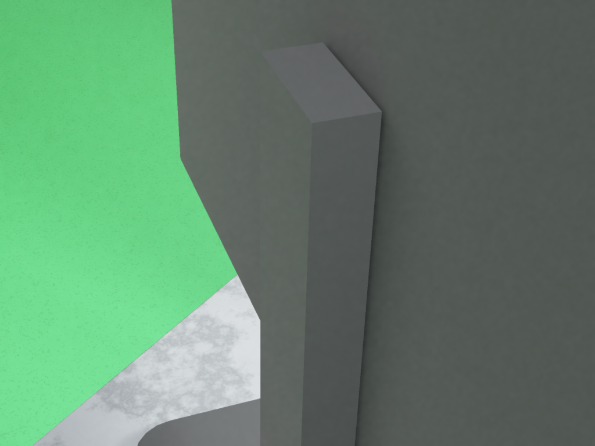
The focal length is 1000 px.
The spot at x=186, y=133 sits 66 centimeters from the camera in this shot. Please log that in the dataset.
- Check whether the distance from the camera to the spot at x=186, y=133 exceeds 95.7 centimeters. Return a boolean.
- false
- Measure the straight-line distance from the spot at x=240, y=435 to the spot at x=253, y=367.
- 6.6 centimeters
